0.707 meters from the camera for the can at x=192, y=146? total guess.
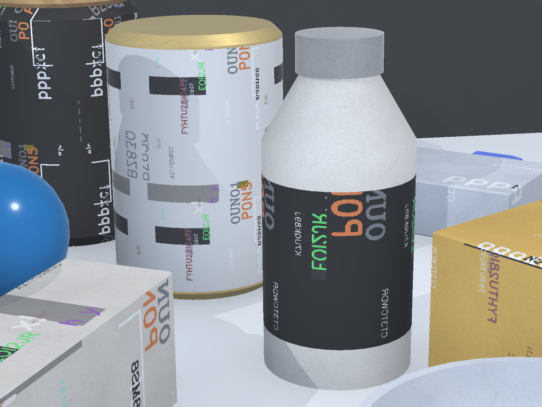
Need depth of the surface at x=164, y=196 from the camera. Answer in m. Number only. 0.45
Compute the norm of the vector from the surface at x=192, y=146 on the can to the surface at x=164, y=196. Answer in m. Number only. 0.024
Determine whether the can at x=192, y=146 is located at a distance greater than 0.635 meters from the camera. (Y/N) N.
